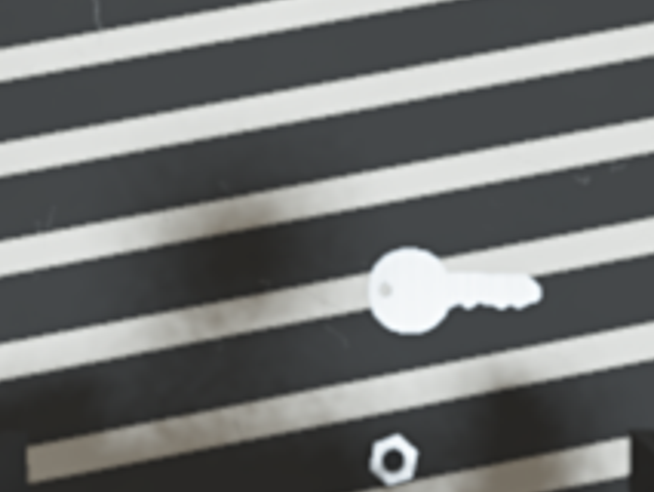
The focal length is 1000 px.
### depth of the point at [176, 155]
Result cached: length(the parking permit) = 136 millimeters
265 millimeters

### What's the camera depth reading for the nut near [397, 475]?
249 millimeters

